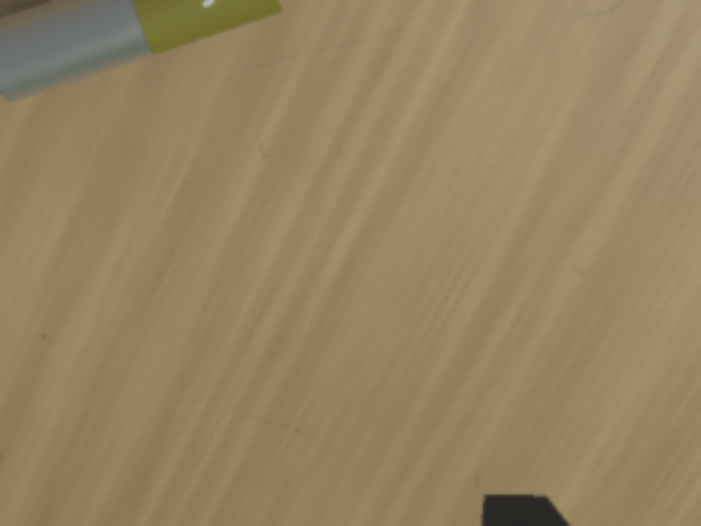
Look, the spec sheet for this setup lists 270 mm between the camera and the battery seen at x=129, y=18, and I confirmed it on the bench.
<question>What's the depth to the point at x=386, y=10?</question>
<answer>295 mm from the camera.</answer>
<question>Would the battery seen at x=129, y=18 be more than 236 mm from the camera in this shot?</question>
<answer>Yep.</answer>
